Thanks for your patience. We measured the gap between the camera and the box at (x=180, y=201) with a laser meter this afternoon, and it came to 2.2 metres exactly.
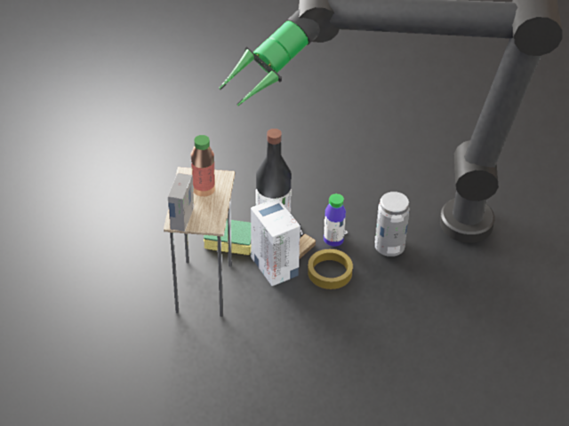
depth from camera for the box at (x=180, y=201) 2.2 metres
